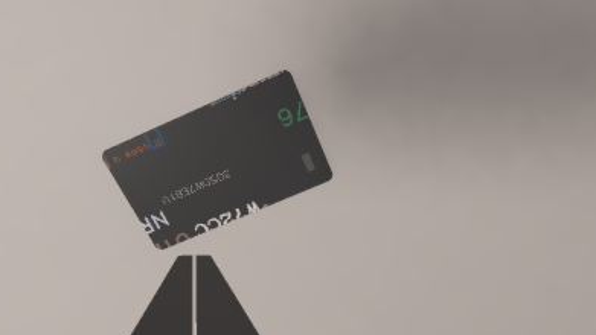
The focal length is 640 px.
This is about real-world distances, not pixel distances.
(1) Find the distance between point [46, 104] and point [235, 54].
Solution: 7.9cm
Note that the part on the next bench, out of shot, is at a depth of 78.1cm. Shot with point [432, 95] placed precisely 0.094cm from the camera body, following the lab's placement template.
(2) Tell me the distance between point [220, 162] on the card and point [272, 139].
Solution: 2.4cm
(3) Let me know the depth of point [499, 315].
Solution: 32.6cm
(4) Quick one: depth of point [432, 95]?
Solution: 0.094cm can't be right. It looks like about 27.1cm.
